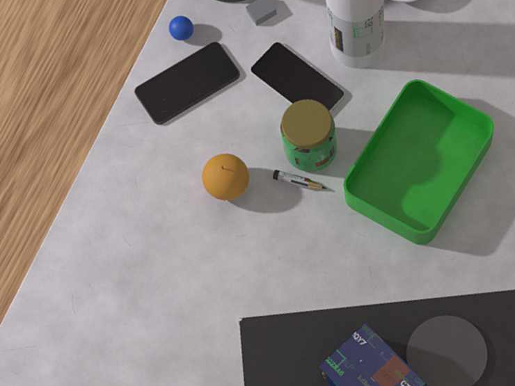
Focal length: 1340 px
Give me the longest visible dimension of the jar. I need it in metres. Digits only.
0.11
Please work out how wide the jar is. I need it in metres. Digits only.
0.08
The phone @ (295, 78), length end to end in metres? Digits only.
0.15
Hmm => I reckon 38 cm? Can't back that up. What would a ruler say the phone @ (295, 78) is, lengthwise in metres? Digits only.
0.15
